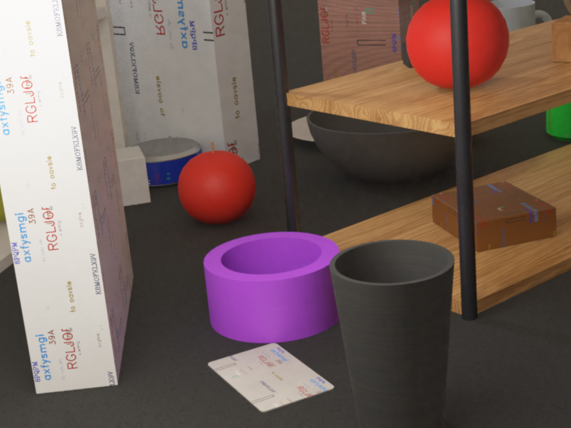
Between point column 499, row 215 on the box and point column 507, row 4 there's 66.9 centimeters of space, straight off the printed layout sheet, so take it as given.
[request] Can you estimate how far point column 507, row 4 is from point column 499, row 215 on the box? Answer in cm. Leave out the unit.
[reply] 66.9
